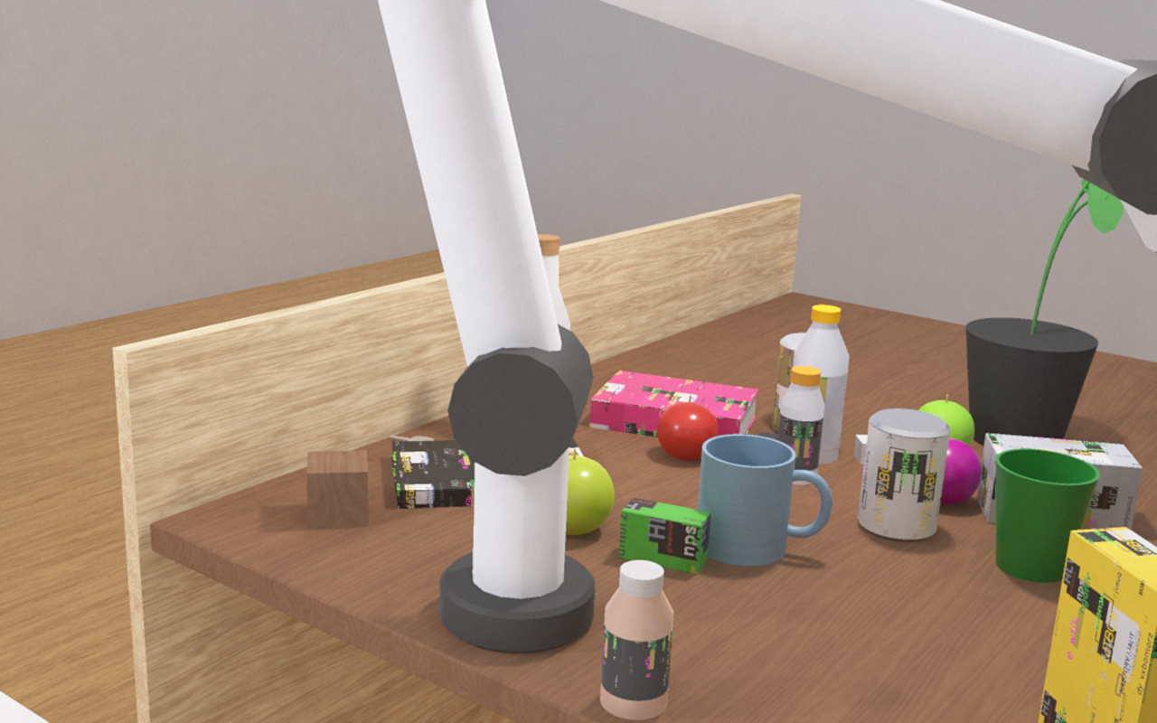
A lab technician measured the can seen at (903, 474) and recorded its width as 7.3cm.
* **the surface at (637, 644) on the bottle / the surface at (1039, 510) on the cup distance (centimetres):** 42.9
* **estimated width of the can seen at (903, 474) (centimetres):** 7.3
